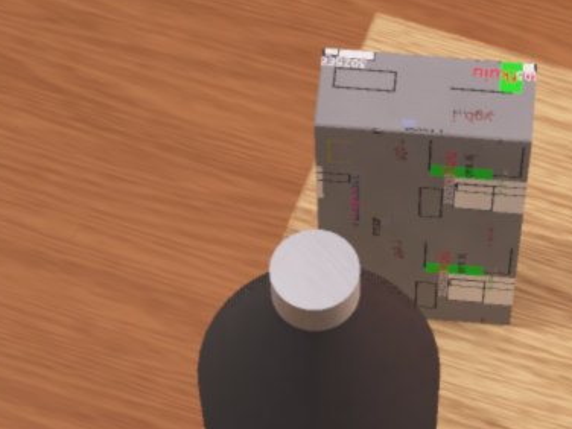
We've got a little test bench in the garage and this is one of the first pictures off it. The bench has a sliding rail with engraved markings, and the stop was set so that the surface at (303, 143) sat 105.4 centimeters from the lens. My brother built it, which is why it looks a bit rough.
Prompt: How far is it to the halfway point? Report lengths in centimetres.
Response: 52.7 centimeters.

